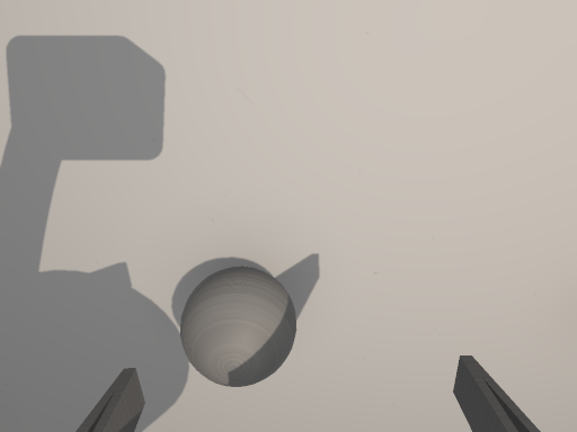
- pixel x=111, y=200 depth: 179 mm
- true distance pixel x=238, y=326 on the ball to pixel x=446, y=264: 121 mm
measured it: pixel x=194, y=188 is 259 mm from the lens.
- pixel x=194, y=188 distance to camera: 259 mm
